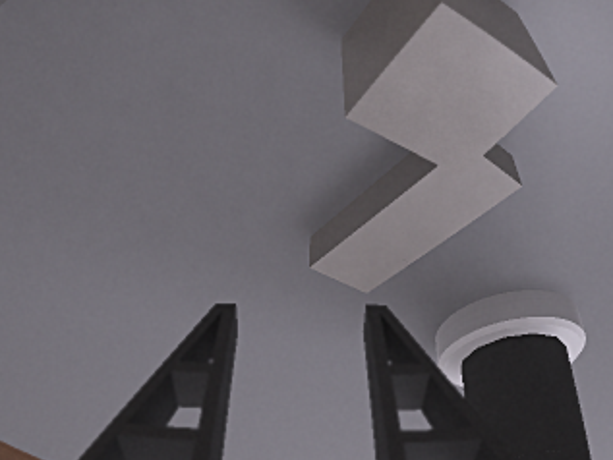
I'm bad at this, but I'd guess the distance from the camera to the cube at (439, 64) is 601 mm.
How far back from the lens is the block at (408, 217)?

212 mm

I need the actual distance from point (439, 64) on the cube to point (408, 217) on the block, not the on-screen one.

89 mm

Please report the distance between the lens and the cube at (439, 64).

131 mm

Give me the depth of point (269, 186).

225 mm

